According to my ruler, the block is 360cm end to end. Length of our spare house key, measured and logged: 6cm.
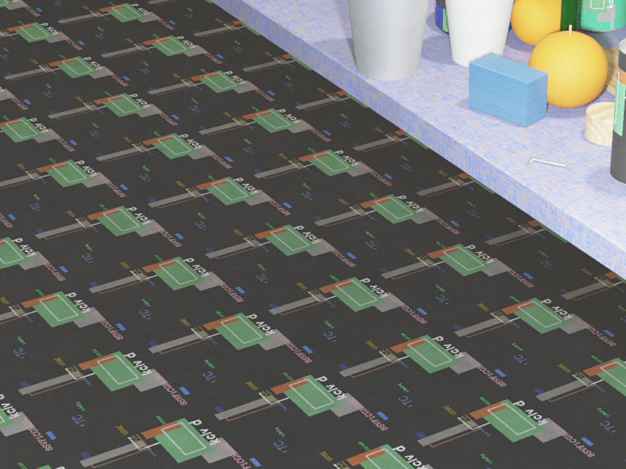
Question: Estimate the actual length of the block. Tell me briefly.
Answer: About 8cm, going by the photo. Is 360cm a typo?

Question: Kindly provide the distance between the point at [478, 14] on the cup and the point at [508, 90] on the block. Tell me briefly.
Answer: About 12cm, straight-line.

